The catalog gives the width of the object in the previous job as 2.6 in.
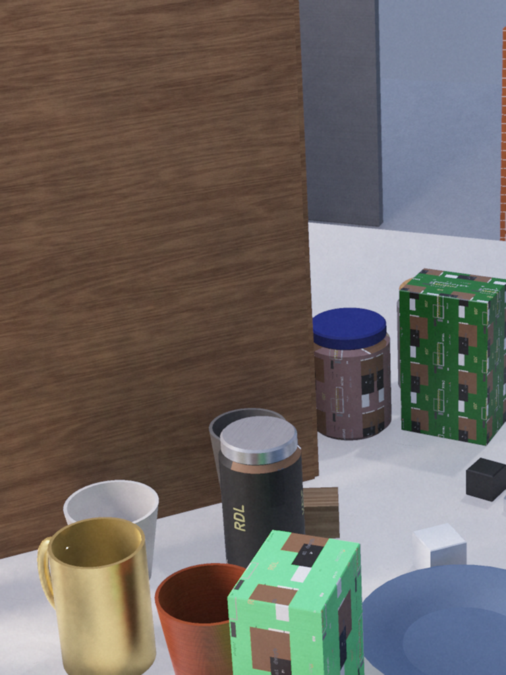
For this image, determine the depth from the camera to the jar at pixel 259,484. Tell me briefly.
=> Around 49.1 in.
